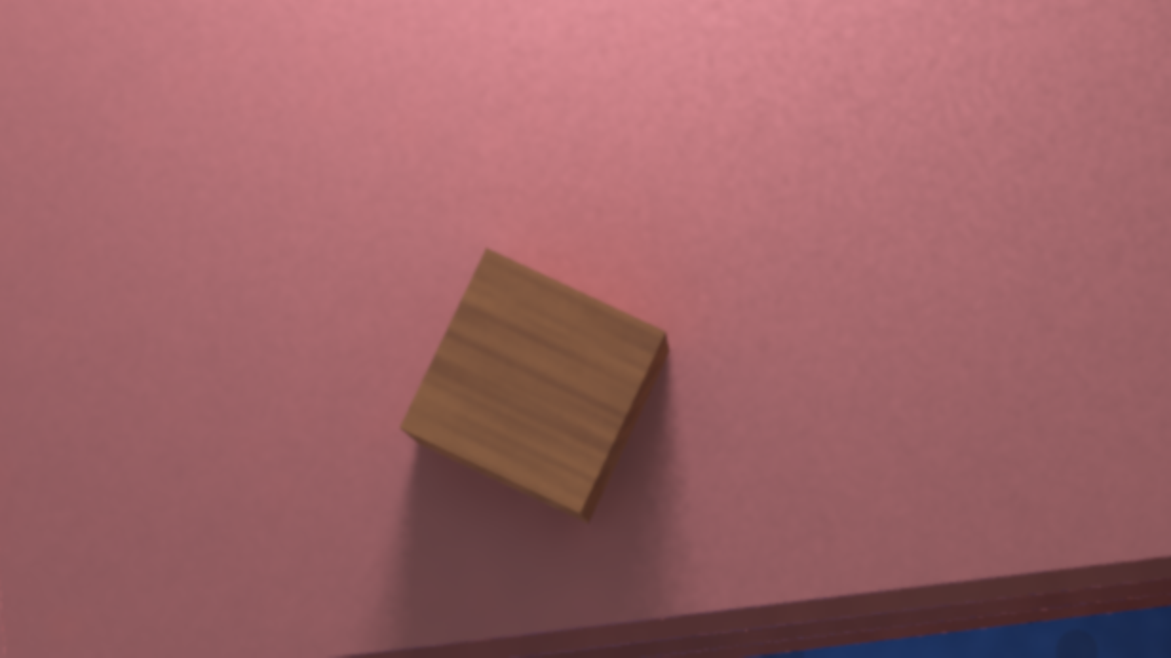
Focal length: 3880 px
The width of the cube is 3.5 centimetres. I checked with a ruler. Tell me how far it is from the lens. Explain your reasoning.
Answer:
True size ≈ 3.5 cm (your figure)
Opposite edges: (441, 339), (631, 429)
Size in the image = √((631 − 441)² + (429 − 339)²) = 210 px
Distance from the camera = focal length × true size / size in the image = 3880 × 3.5 / 210 = 64.7 cm
